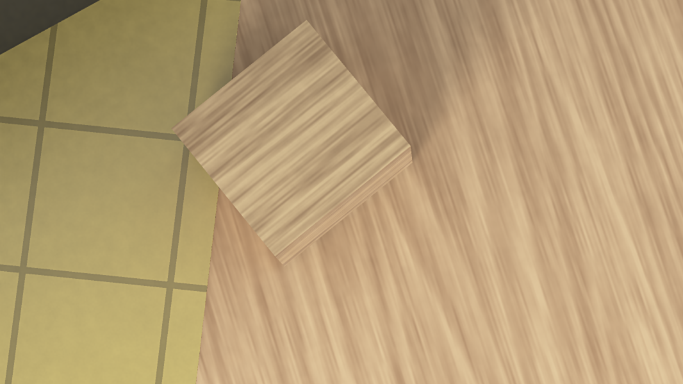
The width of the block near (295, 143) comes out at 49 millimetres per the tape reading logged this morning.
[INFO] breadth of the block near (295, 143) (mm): 49
